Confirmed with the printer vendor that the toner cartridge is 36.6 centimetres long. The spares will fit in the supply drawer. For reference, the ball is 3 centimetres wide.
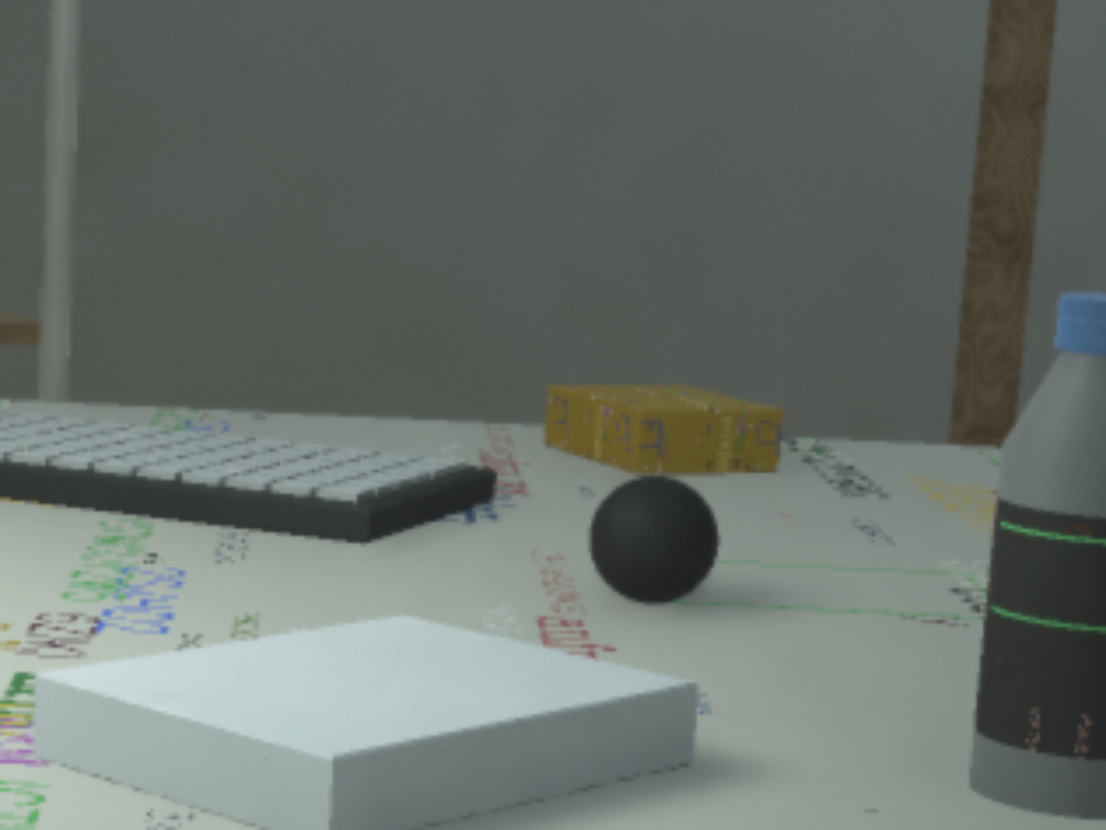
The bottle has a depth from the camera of 50.2 centimetres.
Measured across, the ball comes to 3 centimetres.
